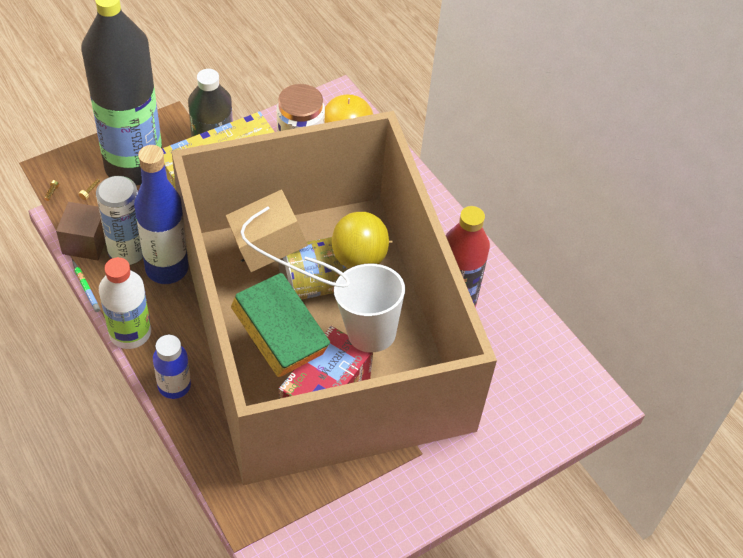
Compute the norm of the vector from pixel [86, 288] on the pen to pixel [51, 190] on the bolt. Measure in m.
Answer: about 0.18 m
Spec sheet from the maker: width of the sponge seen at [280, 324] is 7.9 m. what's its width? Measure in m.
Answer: 7.9 m can't be right. It looks like about 0.08 m.
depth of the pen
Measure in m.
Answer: about 1.56 m
